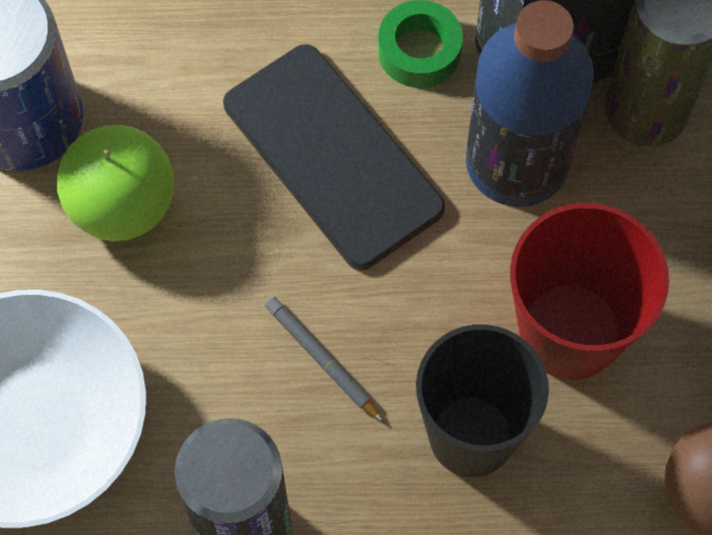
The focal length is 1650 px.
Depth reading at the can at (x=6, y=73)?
92.4 cm
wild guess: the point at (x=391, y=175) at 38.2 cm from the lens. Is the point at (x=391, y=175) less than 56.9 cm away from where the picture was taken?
no
